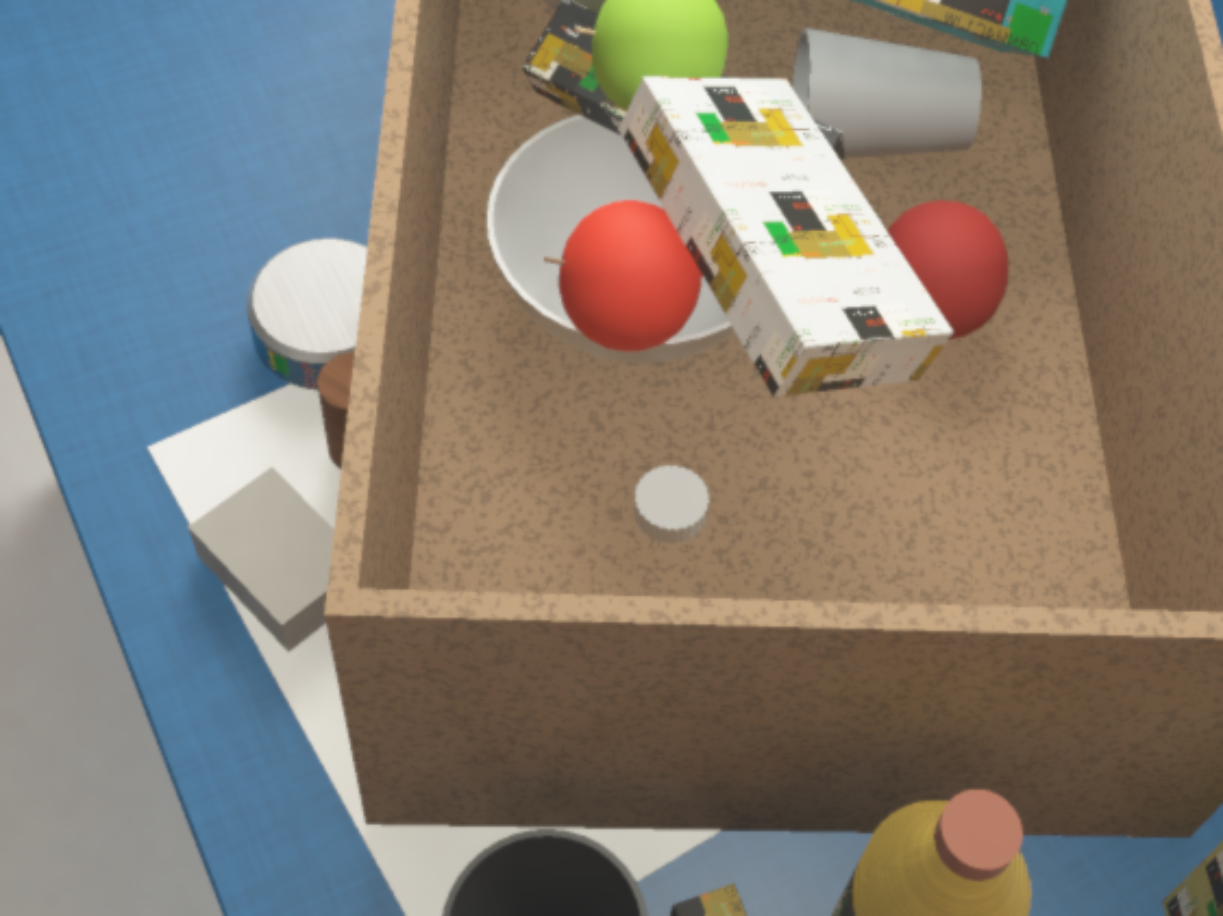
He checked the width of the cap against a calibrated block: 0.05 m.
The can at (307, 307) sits 1.19 m from the camera.
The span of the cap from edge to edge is 0.05 m.
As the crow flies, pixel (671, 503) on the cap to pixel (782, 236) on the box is 0.22 m.
